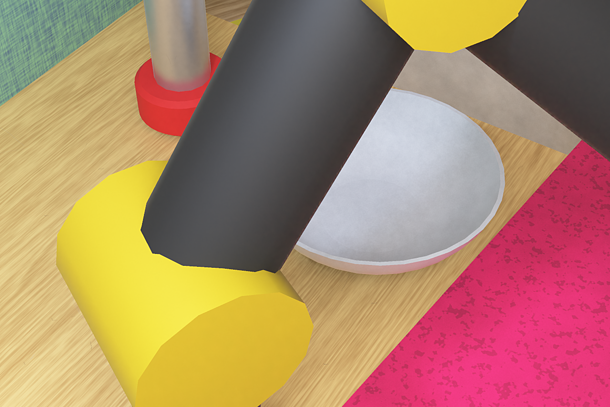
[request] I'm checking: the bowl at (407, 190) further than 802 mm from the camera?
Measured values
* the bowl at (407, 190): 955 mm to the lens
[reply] Yes
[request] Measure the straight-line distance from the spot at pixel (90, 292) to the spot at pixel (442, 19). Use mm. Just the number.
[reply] 231
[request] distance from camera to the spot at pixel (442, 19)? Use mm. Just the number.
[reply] 436
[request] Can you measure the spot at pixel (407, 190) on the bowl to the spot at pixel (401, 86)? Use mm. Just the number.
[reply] 690
